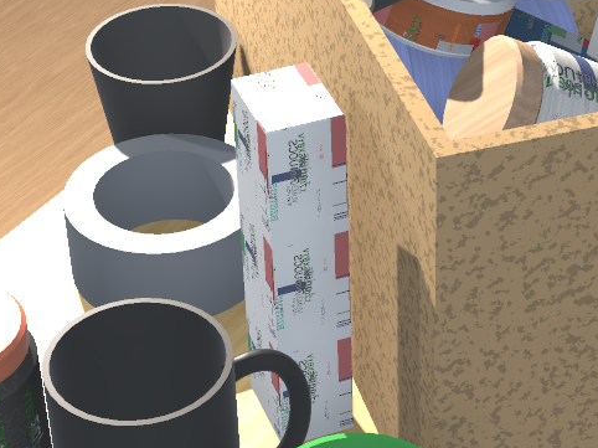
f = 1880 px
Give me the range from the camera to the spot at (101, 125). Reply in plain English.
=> About 2.671 metres from the camera.
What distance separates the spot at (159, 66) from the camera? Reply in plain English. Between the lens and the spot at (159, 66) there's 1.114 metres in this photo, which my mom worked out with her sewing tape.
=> Based on your figure, 1.114 metres.
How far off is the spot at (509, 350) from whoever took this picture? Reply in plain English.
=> 0.799 metres.
